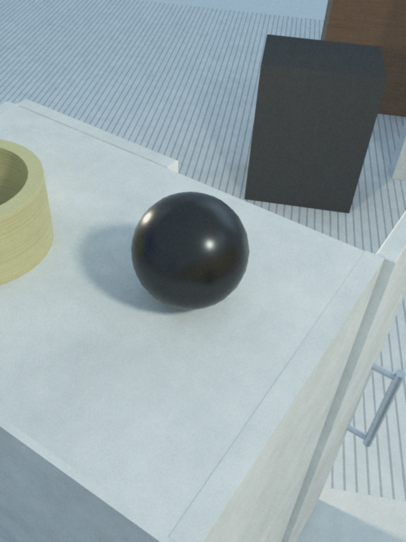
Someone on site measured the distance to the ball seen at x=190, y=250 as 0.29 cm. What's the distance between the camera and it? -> That 0.29 cm doesn't fit this picture. I'd estimate 0.288 metres.
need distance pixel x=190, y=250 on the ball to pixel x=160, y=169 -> 0.169 metres
